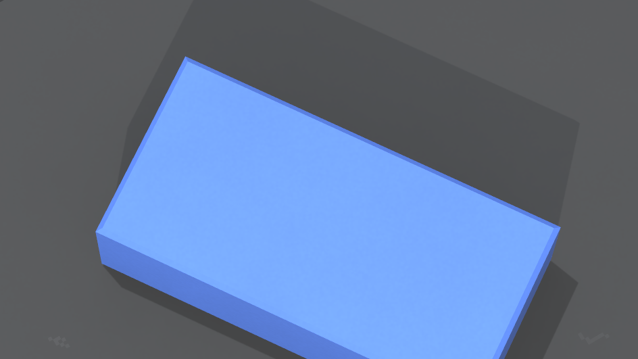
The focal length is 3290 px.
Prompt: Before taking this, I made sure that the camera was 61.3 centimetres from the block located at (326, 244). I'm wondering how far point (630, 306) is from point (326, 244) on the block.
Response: 6.4 centimetres

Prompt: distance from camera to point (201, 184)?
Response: 61.6 centimetres

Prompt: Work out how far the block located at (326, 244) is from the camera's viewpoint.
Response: 61.3 centimetres

